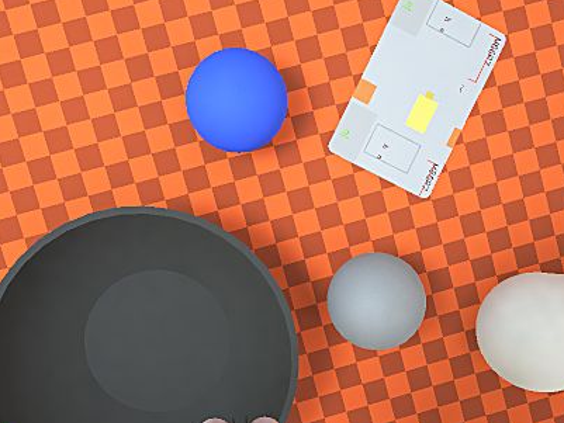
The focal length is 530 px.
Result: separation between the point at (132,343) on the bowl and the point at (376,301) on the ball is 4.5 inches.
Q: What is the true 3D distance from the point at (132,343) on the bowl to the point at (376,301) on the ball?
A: It comes to 4.5 inches.
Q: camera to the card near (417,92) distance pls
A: It's 10 inches away.
